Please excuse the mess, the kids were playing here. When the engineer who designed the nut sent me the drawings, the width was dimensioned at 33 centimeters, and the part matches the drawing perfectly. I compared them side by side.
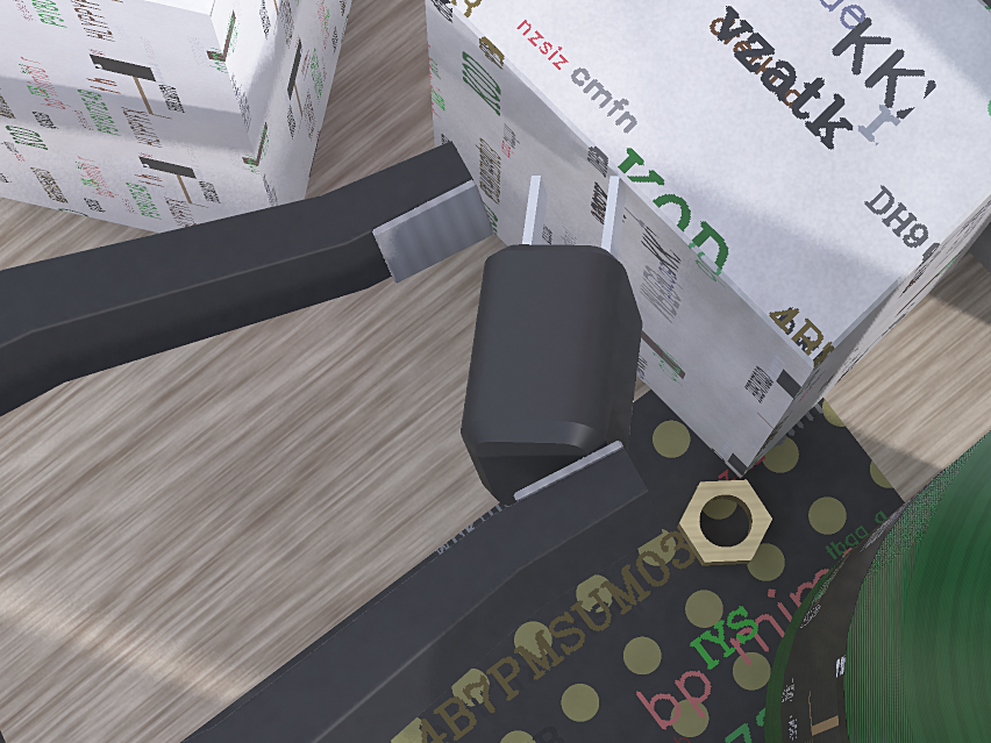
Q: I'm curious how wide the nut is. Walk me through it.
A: 33 centimeters can't be right, so I'll go by the picture.
Distance ≈ 69.5 cm
Opposite edges: (689, 505), (760, 540)
Apparent span = √((760 - 689)² + (540 - 505)²) = 79 px
Focal length ≈ 3500 px
Real span = distance · apparent span / focal length = 69.5 · 79 / 3500 = 1.6 cm
